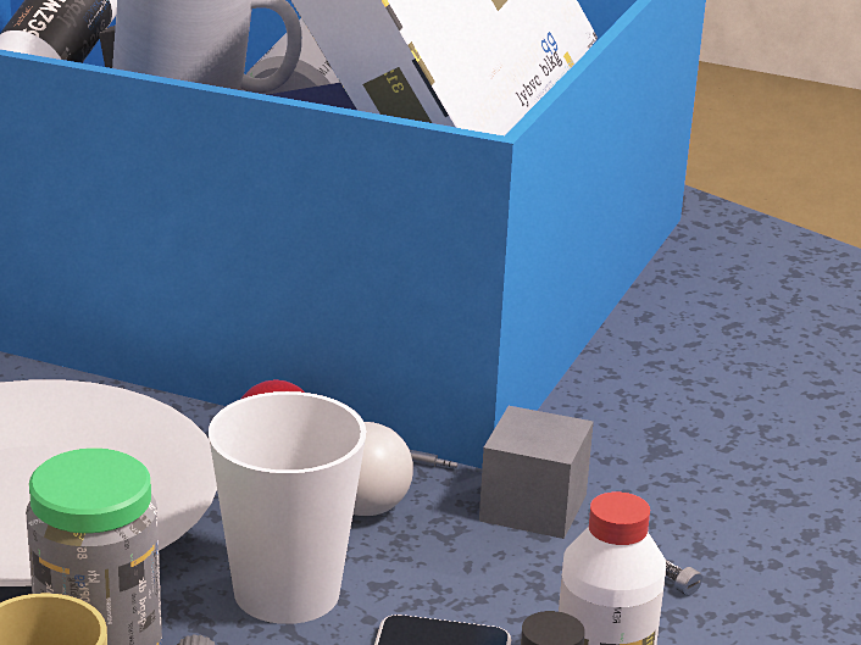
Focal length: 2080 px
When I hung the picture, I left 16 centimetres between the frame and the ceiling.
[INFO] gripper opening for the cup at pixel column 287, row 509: 7 centimetres
